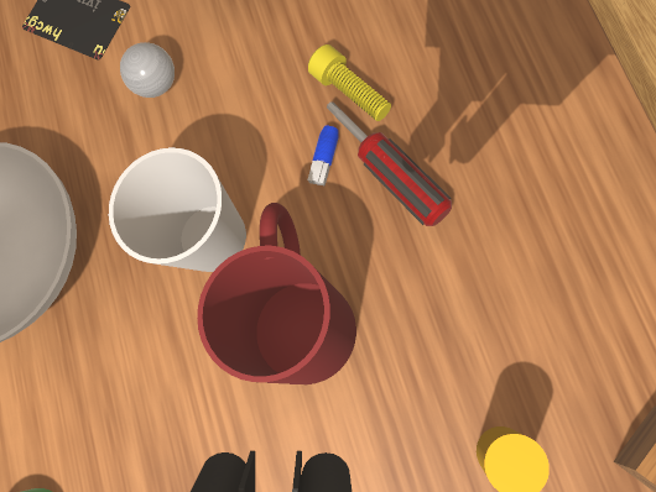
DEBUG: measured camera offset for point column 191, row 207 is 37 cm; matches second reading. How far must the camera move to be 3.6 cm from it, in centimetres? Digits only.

33.4

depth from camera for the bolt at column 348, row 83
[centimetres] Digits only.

36.4

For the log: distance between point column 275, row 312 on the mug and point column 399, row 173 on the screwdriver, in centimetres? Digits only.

10.9

